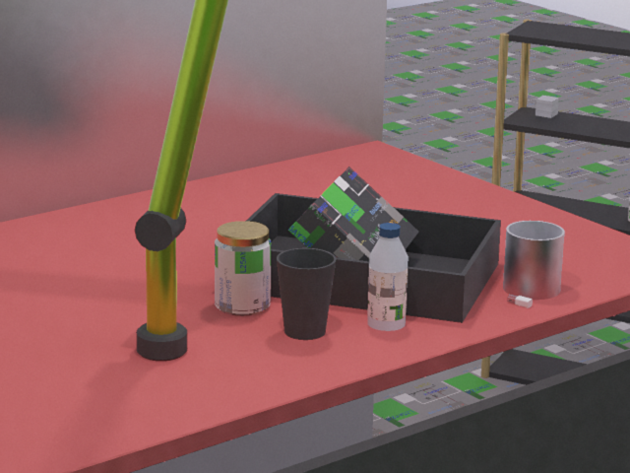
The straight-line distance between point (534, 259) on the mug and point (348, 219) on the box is 1ft.
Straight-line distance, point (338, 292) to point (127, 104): 2ft.
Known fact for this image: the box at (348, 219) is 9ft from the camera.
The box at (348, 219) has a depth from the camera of 9ft.
